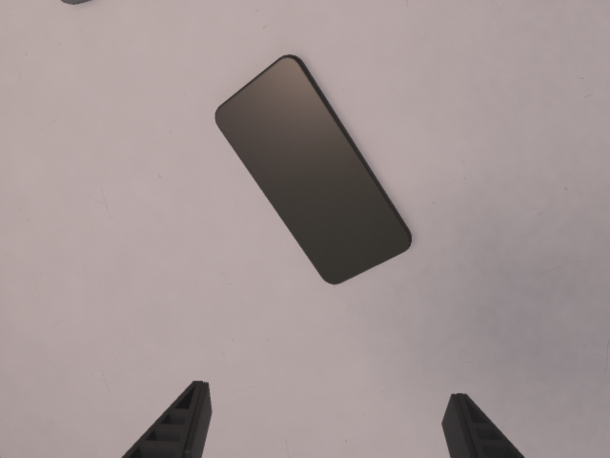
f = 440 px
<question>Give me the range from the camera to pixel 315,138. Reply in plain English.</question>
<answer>The scene depth at pixel 315,138 is 0.275 m.</answer>
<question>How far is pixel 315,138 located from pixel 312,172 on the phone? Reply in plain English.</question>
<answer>In the real scene, pixel 312,172 on the phone and pixel 315,138 are separated by 0.022 m, point to point.</answer>
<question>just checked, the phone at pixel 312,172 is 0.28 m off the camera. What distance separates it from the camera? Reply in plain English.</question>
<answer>The depth of the phone at pixel 312,172 is 0.28 m.</answer>
